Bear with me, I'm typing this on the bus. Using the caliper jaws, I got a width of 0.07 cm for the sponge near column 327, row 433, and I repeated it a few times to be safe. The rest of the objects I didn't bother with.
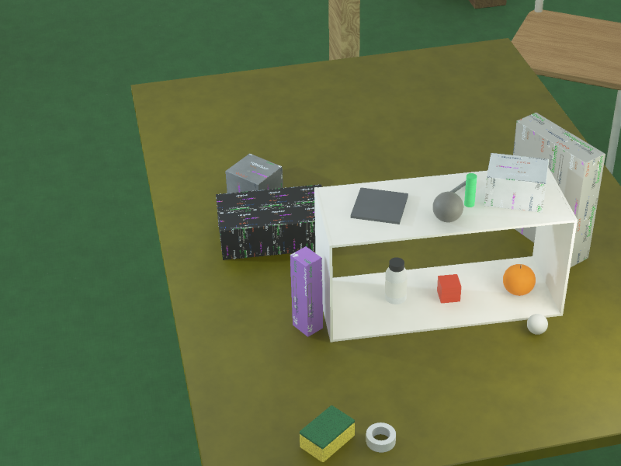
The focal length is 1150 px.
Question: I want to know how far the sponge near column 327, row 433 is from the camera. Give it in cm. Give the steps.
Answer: 0.07 cm can't be right, so I'll go by the picture.
True span ~ 6.5 cm
Edge pixels: (315, 419), (340, 447)
Apparent span = sqrt((340 - 315)**2 + (447 - 419)**2) = 38 px
Distance from the camera = focal length * true span / apparent span = 1150 * 6.5 / 38 = 196.7 cm
